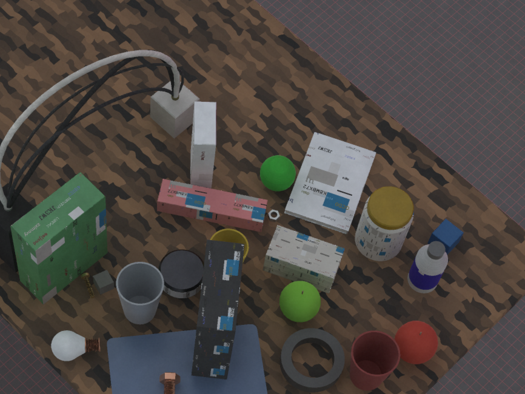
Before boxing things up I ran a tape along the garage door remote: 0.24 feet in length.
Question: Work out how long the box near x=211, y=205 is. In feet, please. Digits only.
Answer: 0.6

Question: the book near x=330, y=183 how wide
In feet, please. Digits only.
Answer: 0.4

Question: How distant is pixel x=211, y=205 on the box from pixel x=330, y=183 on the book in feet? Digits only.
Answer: 0.8

